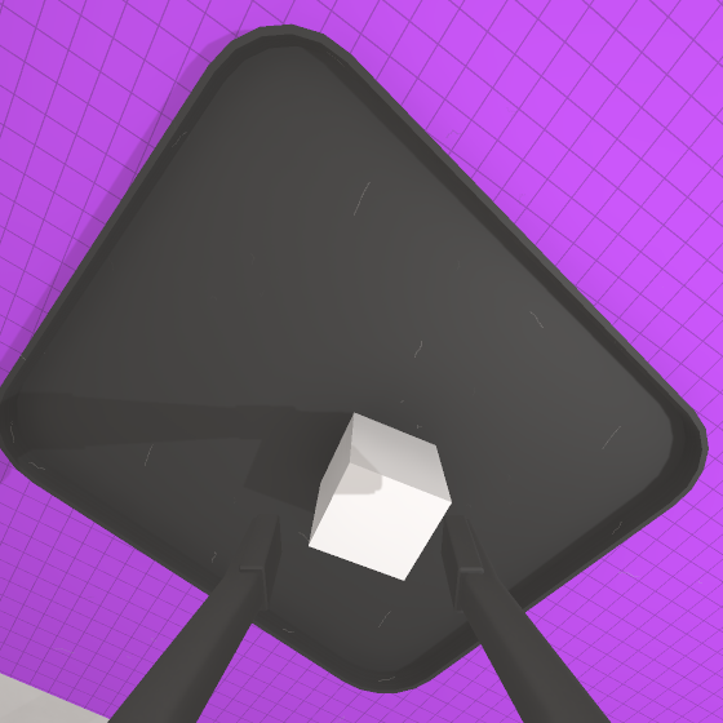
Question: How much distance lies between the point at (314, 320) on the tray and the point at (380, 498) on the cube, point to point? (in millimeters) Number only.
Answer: 76

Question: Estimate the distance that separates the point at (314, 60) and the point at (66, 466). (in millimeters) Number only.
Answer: 208

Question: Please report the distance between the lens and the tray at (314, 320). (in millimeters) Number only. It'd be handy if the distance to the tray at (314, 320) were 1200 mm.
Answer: 176

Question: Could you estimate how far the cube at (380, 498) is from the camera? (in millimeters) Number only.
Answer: 155

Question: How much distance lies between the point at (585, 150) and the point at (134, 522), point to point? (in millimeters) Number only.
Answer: 260

